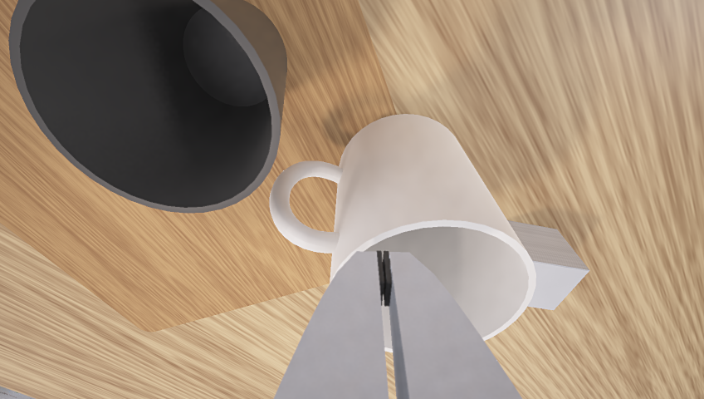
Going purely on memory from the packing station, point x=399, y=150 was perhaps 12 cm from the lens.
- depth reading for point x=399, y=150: 16.9 cm
